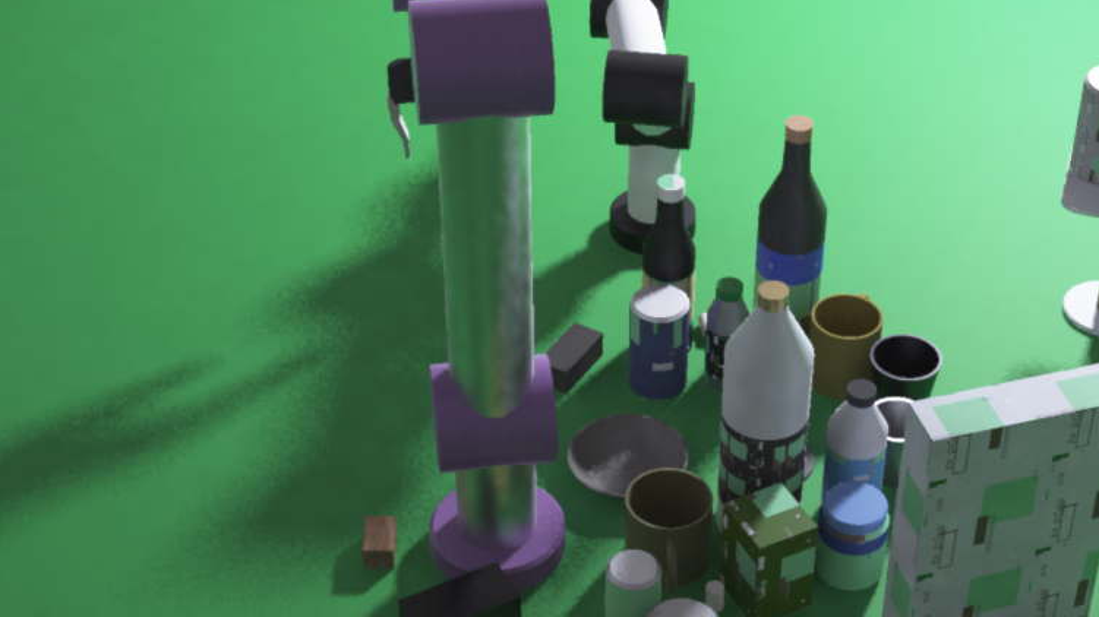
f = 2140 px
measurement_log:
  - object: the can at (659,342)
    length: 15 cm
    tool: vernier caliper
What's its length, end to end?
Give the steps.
Actual size: about 15.0 cm (as stated)
Answer: 15.0 cm
